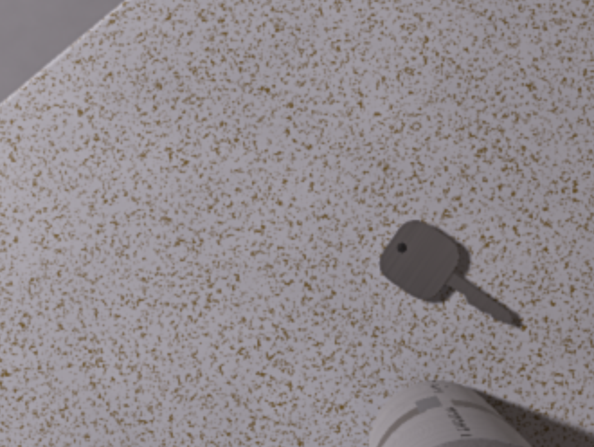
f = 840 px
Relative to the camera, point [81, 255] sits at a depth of 34.4 cm.
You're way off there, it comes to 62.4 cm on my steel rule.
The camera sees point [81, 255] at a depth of 62.4 cm.
